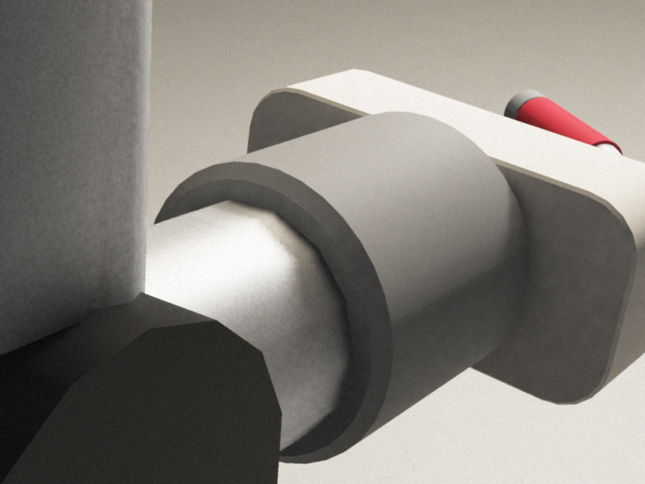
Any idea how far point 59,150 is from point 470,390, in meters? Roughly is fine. 0.72
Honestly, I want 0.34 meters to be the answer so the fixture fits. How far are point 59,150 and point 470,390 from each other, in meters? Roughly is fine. 0.72
